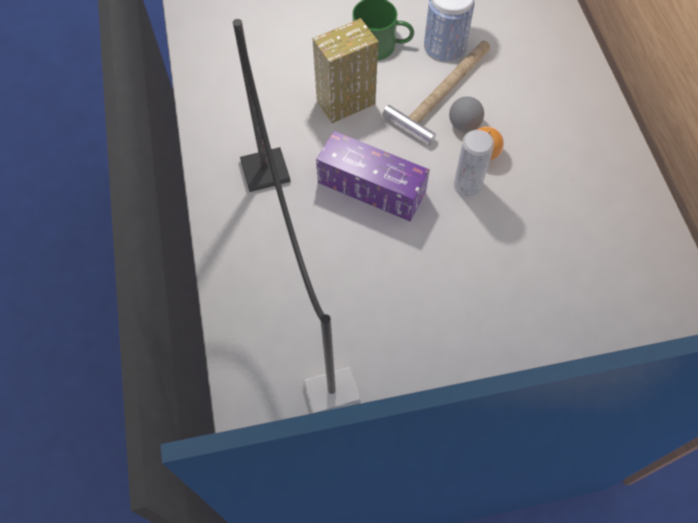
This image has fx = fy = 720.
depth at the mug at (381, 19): 1.49 m
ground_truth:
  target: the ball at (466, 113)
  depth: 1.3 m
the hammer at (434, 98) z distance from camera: 1.36 m
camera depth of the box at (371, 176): 1.22 m
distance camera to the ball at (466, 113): 1.3 m
